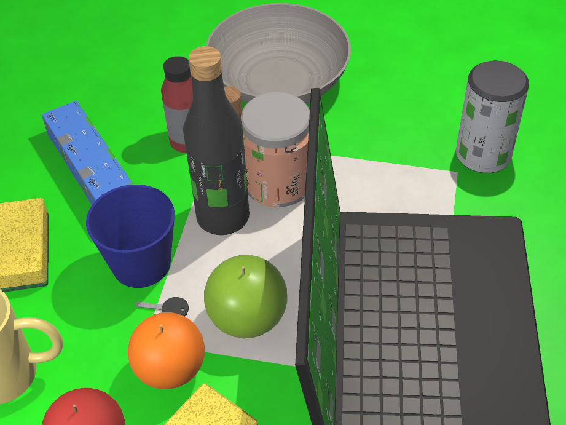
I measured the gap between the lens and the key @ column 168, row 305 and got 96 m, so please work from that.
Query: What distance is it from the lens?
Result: That 96 m doesn't fit this picture. I'd estimate 95.6 cm.
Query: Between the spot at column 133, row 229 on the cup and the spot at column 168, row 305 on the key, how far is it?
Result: 9.9 cm
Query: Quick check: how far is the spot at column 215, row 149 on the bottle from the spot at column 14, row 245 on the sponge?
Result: 24.6 cm
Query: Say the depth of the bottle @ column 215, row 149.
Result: 91.3 cm
